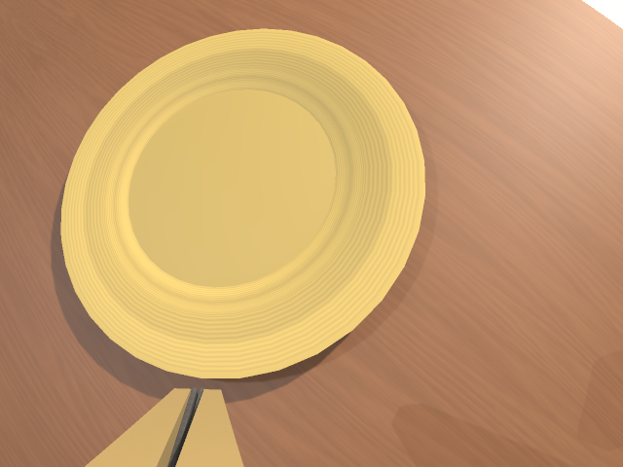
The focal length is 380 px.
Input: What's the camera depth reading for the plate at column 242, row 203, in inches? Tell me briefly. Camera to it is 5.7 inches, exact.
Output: Depth: 5.7 inches.
